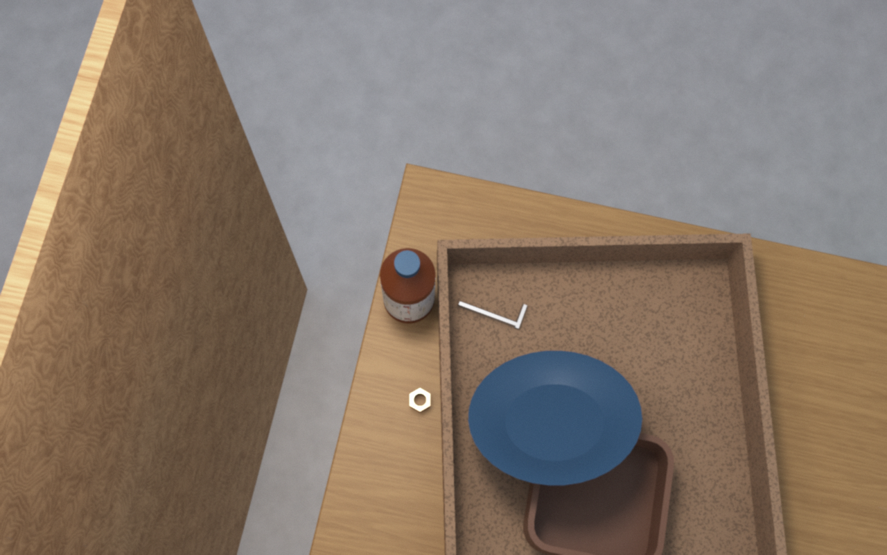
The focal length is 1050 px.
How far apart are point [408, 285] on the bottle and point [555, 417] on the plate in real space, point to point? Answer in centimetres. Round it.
24
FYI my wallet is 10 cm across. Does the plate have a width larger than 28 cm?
no
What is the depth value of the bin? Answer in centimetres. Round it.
131
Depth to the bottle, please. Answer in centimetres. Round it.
125
